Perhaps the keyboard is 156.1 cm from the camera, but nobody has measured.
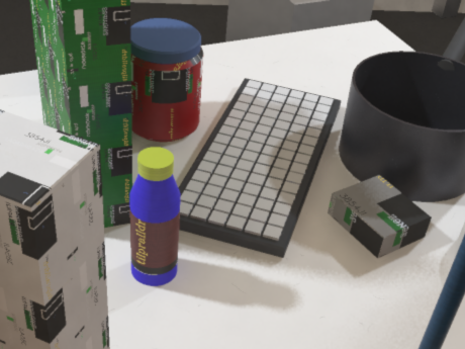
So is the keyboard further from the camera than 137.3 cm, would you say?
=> No.
